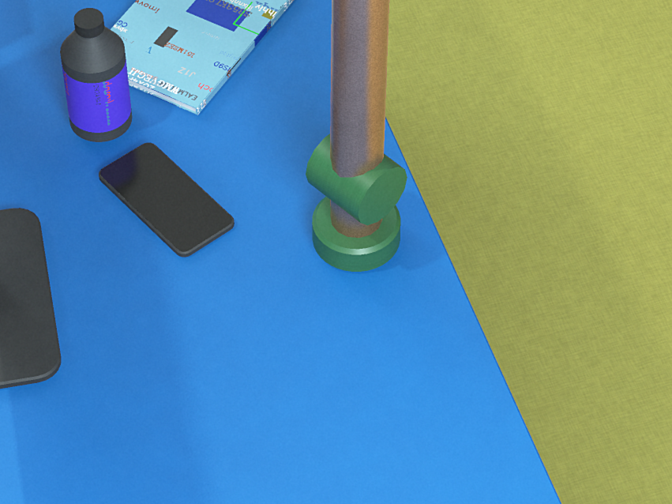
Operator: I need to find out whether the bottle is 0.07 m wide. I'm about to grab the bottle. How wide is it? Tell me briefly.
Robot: That'd be about 0.06 m.
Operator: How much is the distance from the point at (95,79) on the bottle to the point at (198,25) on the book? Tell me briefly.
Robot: Around 0.2 m, point to point.
